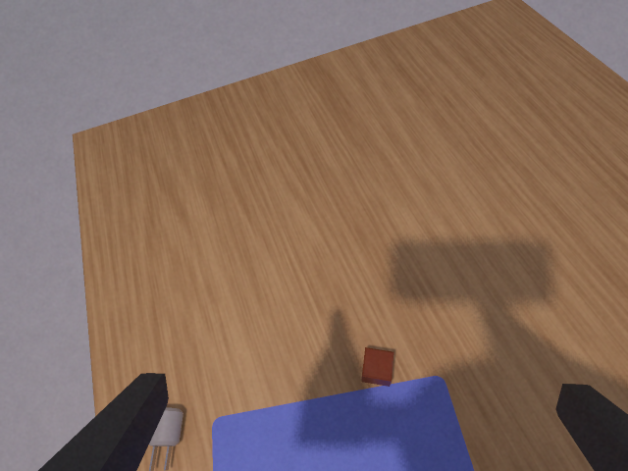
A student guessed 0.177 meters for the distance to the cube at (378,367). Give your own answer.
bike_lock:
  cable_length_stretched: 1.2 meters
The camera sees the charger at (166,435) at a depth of 0.339 meters.
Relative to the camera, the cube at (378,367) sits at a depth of 0.35 meters.
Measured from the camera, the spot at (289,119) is 0.558 meters away.
